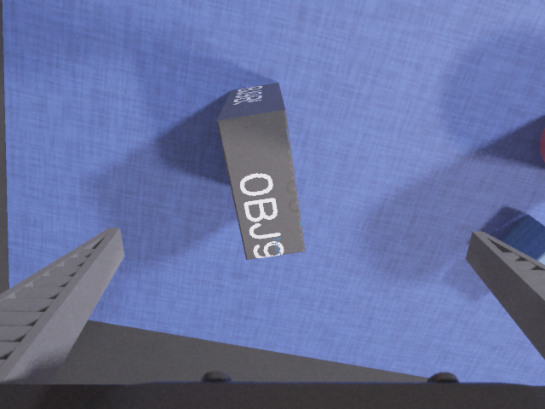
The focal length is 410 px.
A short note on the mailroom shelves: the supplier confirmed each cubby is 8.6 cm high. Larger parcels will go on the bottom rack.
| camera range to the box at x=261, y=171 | 18 cm |
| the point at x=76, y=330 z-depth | 9.6 cm |
